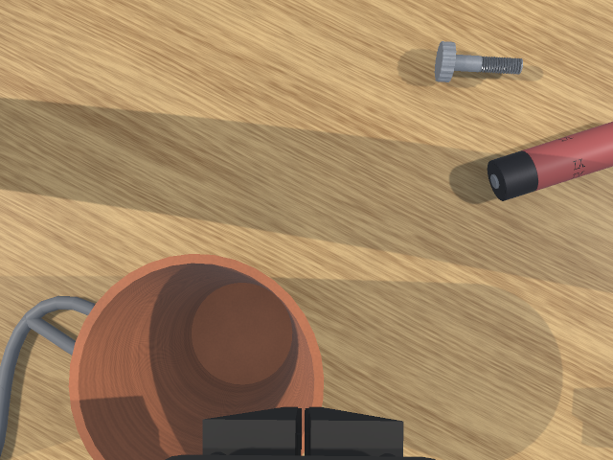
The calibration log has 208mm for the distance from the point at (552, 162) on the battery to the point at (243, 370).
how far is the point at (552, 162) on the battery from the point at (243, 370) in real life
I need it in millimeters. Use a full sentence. Taking depth into account, the point at (552, 162) on the battery and the point at (243, 370) are 208mm apart.
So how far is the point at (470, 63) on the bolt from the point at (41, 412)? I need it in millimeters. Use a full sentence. Taking depth into account, the point at (470, 63) on the bolt and the point at (41, 412) are 322mm apart.
